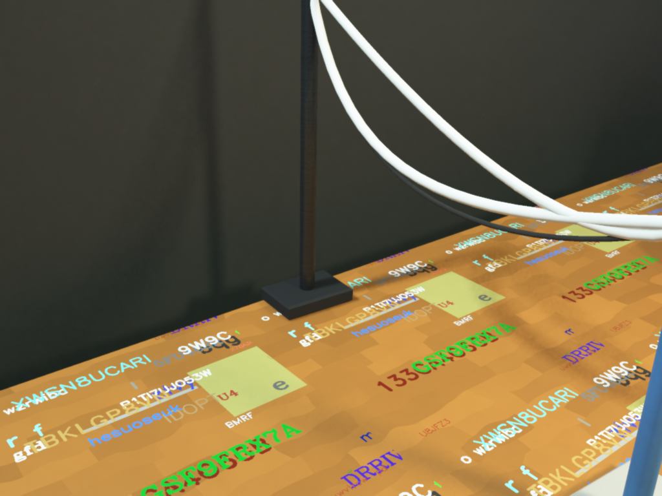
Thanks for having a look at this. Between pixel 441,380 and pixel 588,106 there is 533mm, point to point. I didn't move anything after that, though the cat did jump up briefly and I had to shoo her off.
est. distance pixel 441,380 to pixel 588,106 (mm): 533
